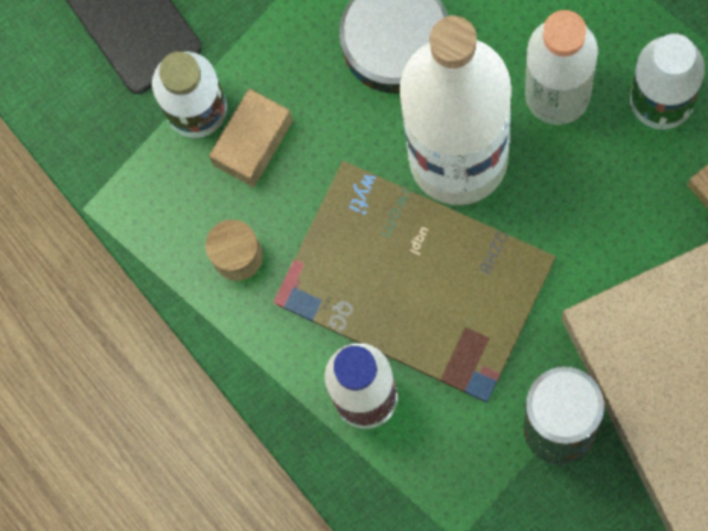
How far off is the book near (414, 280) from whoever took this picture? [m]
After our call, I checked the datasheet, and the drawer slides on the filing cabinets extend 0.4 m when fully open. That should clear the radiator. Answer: 1.7 m
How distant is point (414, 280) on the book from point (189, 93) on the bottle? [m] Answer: 0.2 m
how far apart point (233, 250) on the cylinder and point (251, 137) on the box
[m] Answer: 0.1 m
